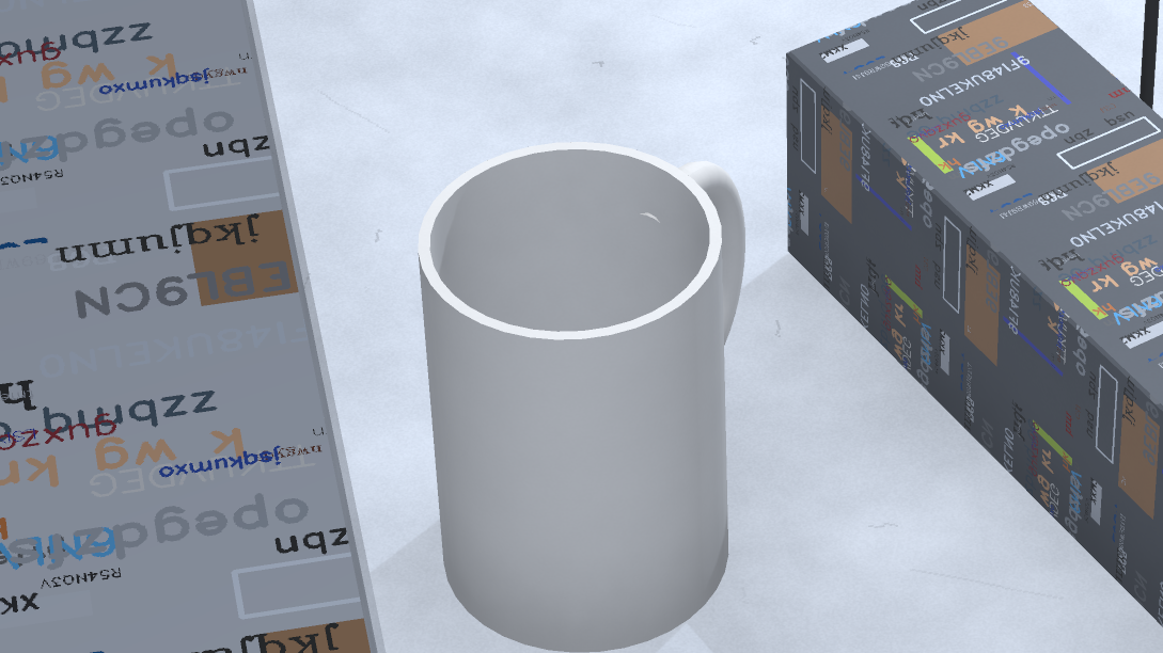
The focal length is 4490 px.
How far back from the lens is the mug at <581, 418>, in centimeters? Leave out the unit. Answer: 111.6
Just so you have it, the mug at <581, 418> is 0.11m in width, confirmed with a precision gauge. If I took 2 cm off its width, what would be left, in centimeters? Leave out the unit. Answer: 9
